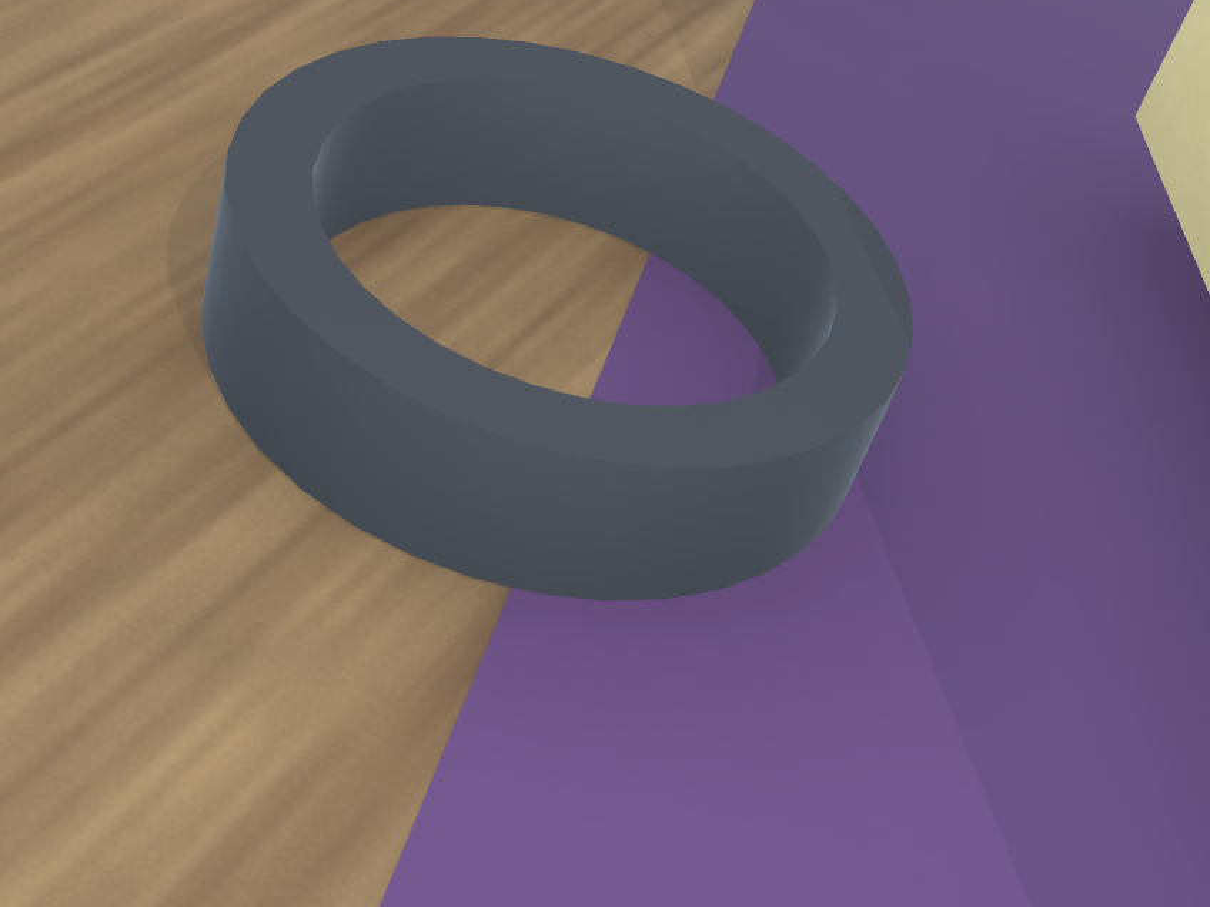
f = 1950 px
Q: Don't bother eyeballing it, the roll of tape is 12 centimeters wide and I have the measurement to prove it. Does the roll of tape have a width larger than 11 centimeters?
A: Yes.
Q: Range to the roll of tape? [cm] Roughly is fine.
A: Depth: 31 centimeters.
